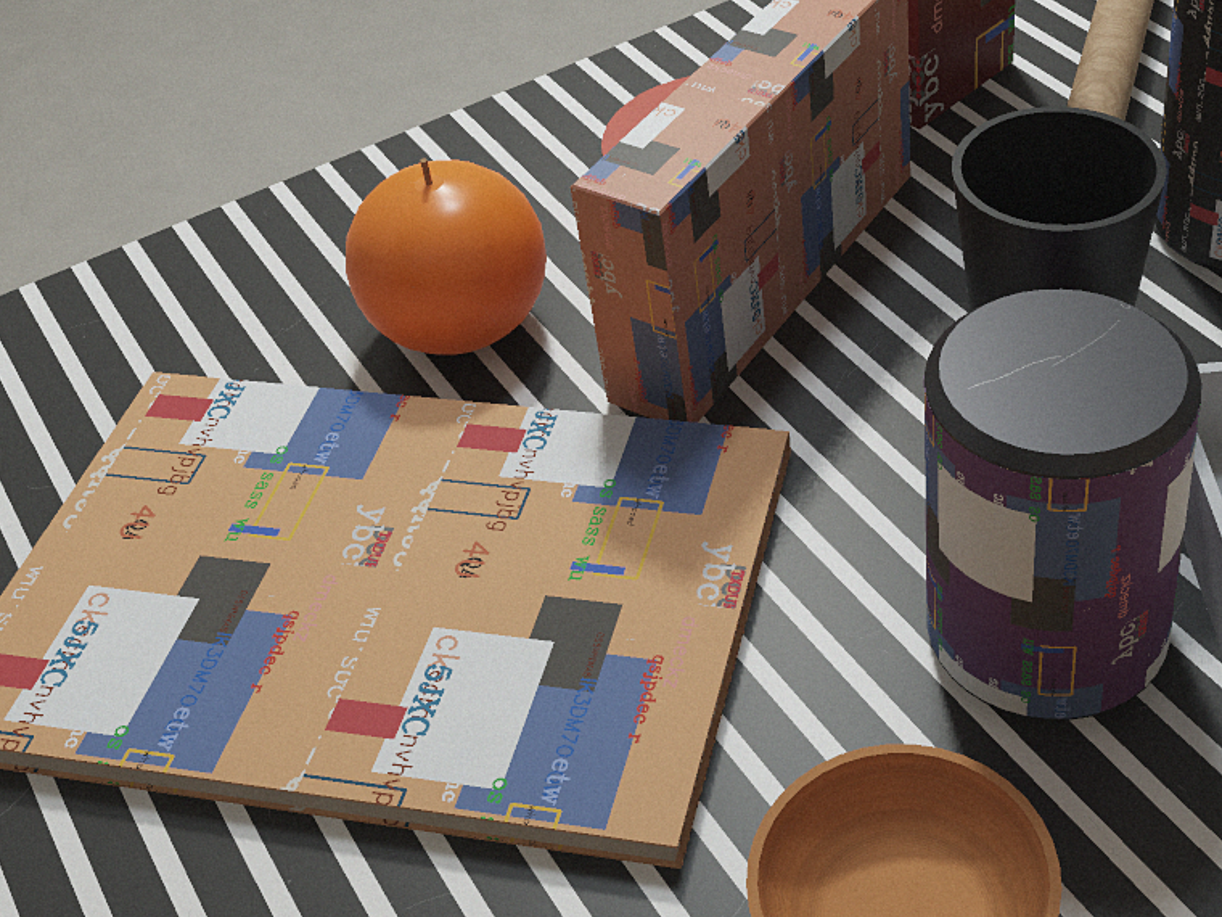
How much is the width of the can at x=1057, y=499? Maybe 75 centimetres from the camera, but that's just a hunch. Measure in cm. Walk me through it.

Depth ≈ 47.8 cm
Edge pixels: (926, 505), (1187, 505)
Span in pixels = 1187 − 926 = 261 px
Focal length ≈ 1740 px
Real span = depth × span in pixels ÷ focal length = 47.8 × 261 ÷ 1740 = 7.2 cm
